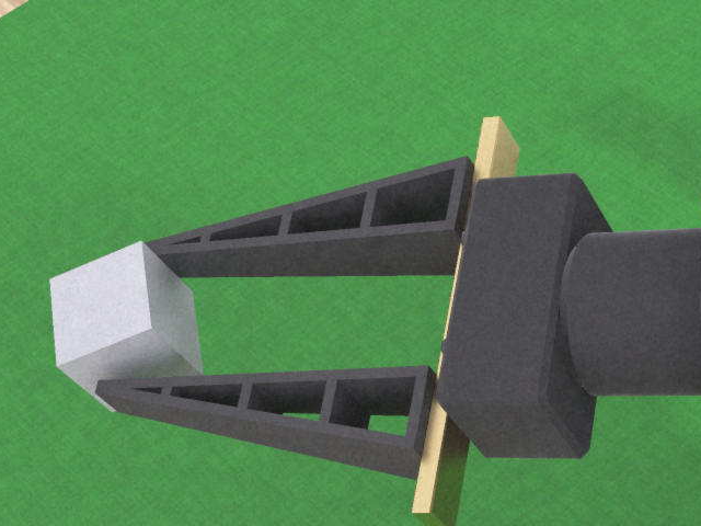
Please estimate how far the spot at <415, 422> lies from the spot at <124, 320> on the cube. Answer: 106 mm
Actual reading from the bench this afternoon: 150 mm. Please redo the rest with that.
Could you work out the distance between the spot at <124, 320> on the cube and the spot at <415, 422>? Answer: 150 mm
